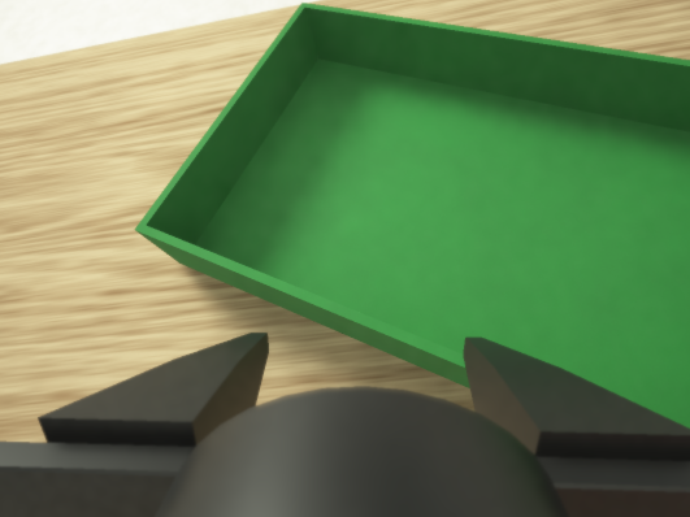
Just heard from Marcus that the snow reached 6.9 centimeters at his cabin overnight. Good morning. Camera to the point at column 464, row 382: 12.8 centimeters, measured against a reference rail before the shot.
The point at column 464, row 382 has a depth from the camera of 12.8 centimeters.
